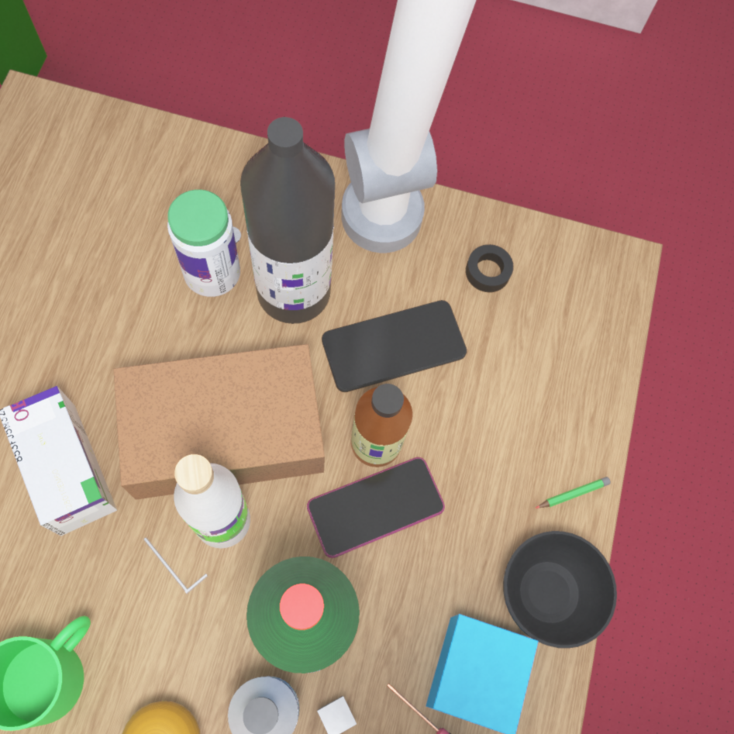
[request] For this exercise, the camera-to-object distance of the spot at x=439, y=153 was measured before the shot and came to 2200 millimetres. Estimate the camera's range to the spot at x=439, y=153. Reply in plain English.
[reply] The z-distance from the camera to the spot at x=439, y=153 is 2200 millimetres.
